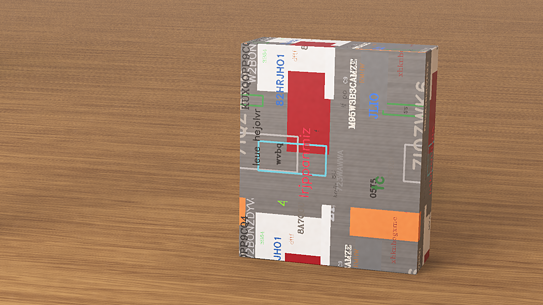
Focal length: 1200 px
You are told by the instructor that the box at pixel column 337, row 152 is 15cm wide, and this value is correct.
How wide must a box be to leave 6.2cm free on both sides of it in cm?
27.4cm.
